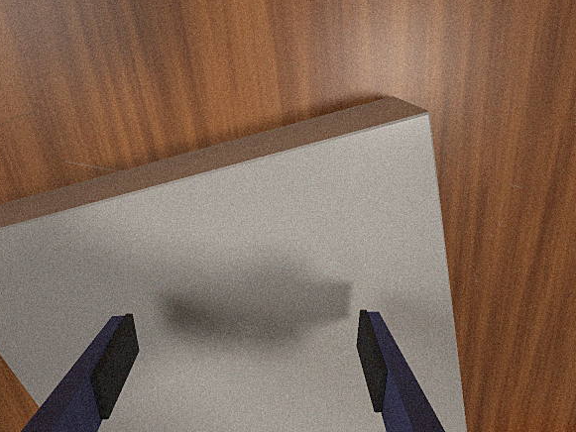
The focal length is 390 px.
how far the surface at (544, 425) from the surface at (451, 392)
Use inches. 5.1 inches
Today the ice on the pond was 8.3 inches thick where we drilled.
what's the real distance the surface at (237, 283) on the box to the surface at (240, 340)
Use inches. 1.1 inches
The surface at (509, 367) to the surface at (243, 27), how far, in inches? 9.1 inches
